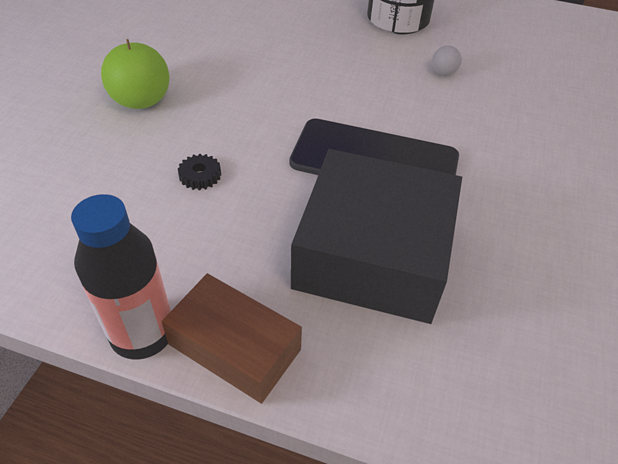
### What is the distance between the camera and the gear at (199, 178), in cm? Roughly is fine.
Approximately 52 cm

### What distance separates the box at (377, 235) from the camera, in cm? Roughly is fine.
Approximately 41 cm

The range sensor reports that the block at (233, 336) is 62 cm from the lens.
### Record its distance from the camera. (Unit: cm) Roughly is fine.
62 cm

